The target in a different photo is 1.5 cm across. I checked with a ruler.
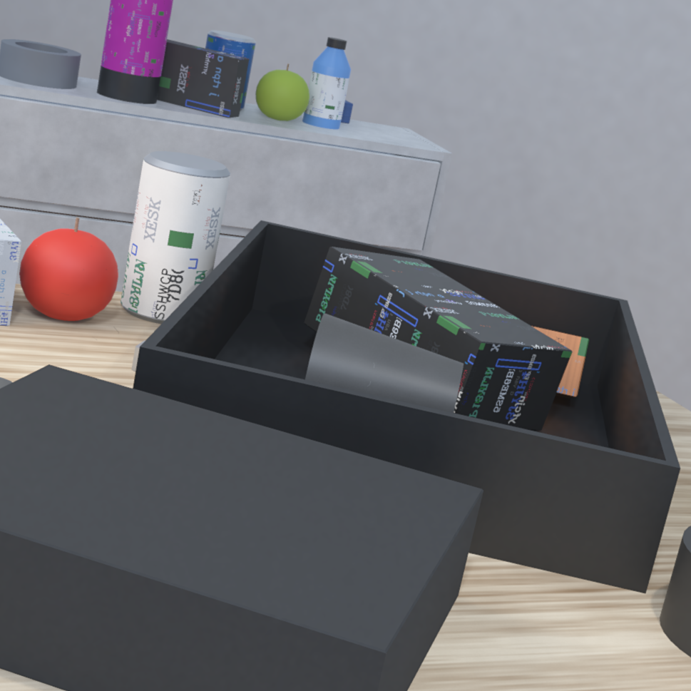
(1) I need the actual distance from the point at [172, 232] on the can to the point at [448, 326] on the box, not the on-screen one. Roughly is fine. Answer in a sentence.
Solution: Going straight from the point at [172, 232] on the can to the point at [448, 326] on the box covers 24 cm.
